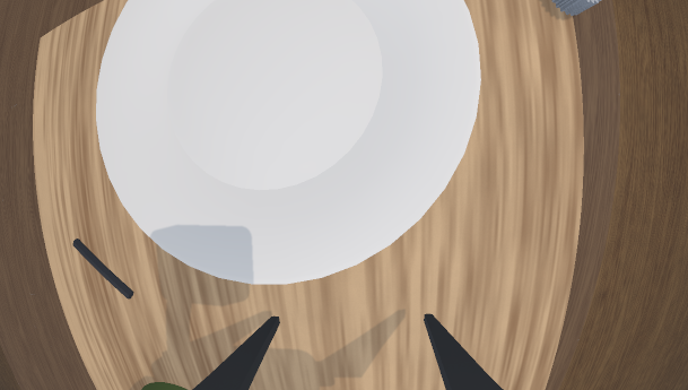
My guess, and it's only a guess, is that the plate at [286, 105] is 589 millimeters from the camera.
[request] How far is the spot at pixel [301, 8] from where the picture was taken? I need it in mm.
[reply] 141
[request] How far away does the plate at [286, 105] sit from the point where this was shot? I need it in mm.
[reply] 147
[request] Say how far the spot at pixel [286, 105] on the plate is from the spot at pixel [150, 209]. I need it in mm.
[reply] 88
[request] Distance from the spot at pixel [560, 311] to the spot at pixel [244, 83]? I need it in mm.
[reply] 225
